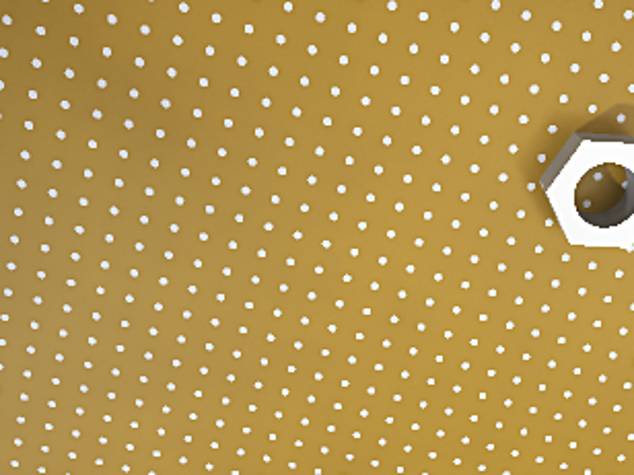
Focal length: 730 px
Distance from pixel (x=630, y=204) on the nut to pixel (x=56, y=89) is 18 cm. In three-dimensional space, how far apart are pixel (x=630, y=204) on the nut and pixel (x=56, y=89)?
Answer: 18 cm
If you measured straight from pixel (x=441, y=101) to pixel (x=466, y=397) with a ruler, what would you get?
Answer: about 10.5 cm
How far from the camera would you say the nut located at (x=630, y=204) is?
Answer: about 21.6 cm
